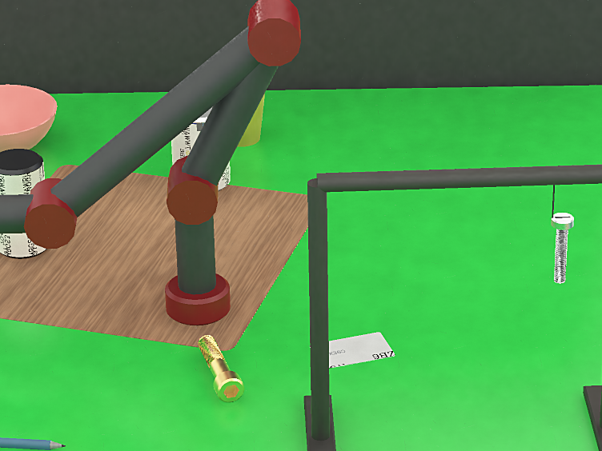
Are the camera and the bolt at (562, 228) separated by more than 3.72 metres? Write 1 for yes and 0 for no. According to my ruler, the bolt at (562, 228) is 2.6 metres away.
0
